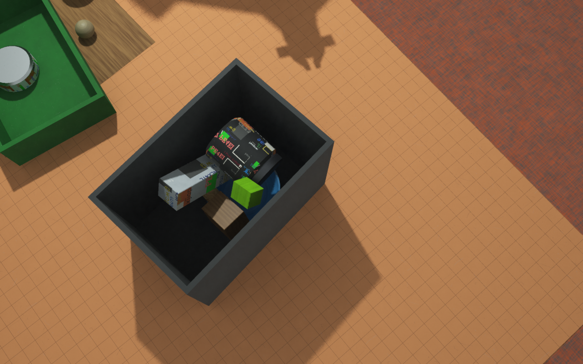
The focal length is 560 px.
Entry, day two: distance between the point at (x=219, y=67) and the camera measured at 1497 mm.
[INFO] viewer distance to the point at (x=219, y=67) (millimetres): 1497
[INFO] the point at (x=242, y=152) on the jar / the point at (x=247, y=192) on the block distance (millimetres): 92
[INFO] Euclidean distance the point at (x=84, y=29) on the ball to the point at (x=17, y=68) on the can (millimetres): 198
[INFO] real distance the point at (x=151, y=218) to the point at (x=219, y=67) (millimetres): 439
